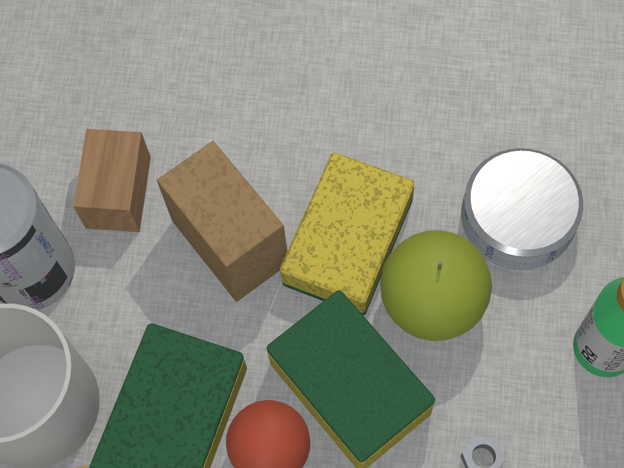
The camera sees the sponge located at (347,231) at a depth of 83 centimeters.
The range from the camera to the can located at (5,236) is 74 centimeters.
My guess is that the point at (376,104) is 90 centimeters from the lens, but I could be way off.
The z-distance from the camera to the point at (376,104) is 91 centimeters.
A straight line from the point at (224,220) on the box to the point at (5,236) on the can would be 15 centimeters long.
